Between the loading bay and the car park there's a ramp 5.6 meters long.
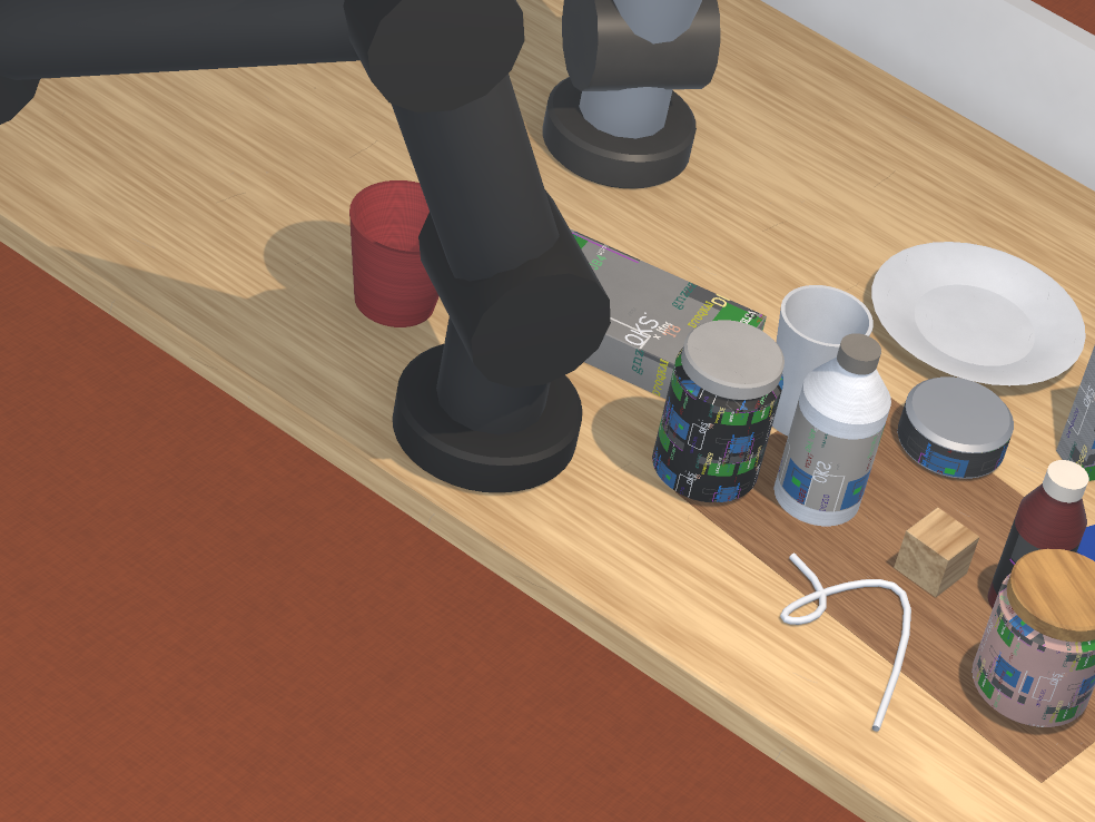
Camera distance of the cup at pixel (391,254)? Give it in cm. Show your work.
Actual span: about 11.1 cm
Edges: (383, 182), (400, 327)
Apparent span = sqrt((400 - 383)^2 + (327 - 182)^2) = 146 px
Focal length: about 3040 px
Distance from the camera = focal length * actual span / apparent span = 3040 * 11.1 / 146 = 231.1 cm
